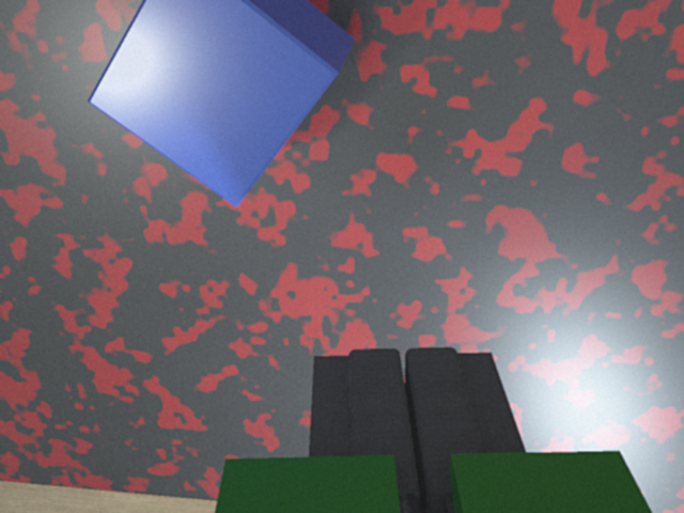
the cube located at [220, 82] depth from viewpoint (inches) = 5
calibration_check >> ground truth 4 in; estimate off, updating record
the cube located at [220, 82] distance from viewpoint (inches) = 4
